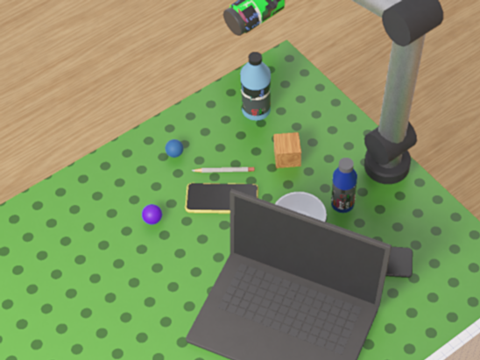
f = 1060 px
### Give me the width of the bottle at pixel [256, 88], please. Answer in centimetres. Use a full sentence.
Measured across, the bottle at pixel [256, 88] comes to 6 cm.

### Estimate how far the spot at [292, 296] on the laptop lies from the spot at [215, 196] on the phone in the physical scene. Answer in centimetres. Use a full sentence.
Between the spot at [215, 196] on the phone and the spot at [292, 296] on the laptop, the distance is 30 cm.

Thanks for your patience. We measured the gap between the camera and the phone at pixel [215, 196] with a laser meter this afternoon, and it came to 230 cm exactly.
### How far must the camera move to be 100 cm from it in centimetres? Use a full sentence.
That would be 130 cm.

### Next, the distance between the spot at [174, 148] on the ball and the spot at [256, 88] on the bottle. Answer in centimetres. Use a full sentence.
The straight-line distance between the spot at [174, 148] on the ball and the spot at [256, 88] on the bottle is 22 cm.

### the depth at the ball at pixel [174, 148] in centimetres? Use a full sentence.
Relative to the camera, the ball at pixel [174, 148] sits at a depth of 234 cm.

